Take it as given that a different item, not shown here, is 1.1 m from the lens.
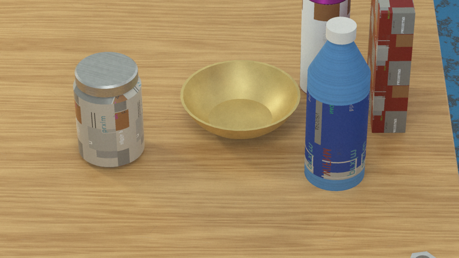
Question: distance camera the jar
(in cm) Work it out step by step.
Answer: Real size ≈ 12.2 cm
Edges: (104, 52), (114, 167)
Size in the image = sqrt((114 - 104)^2 + (167 - 52)^2) = 115 px
Focal length ≈ 1470 px
Depth = focal length * real size / size in the image = 1470 * 12.2 / 115 = 155.9 cm
